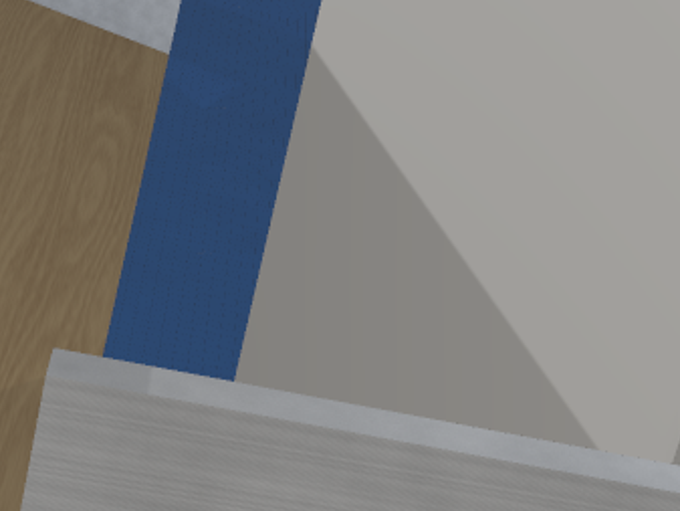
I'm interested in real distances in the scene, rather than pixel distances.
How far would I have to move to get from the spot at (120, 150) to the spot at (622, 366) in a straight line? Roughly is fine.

Approximately 351cm

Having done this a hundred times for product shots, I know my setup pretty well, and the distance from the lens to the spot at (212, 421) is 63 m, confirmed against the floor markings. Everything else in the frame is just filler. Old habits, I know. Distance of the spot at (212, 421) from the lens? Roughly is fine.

About 63cm, going by the photo. Is 63 m a typo?

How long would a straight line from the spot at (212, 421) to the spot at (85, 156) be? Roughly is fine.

Approximately 362cm

